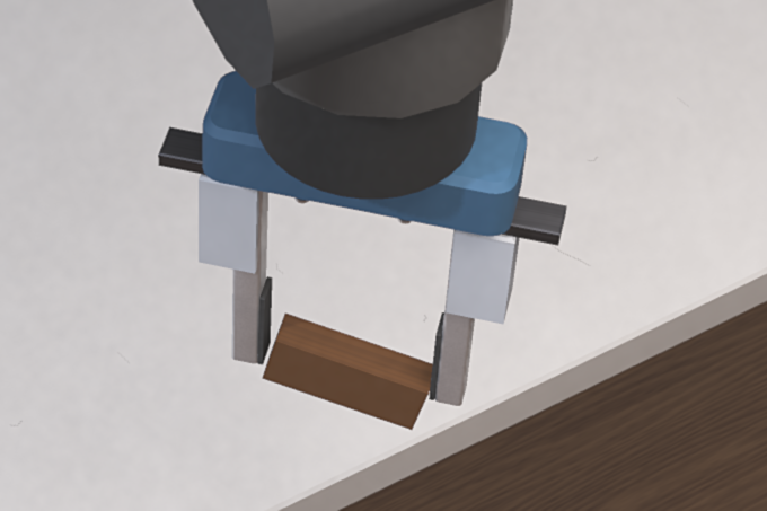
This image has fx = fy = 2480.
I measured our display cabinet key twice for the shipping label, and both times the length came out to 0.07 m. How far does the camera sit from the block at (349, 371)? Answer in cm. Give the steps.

Real size ≈ 5.7 cm
Edges: (272, 345), (425, 398)
Size in the image = sqrt((425 - 272)^2 + (398 - 345)^2) = 162 px
Distance from the camera = focal length * real size / size in the image = 2480 * 5.7 / 162 = 87.3 cm
